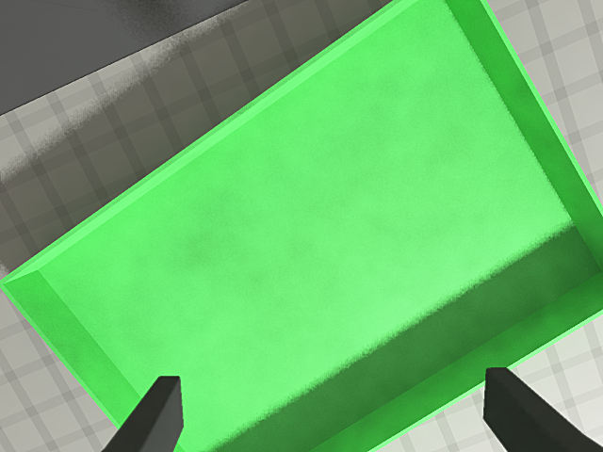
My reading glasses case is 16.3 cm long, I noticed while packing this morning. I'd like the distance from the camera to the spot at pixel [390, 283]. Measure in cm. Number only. 22.9
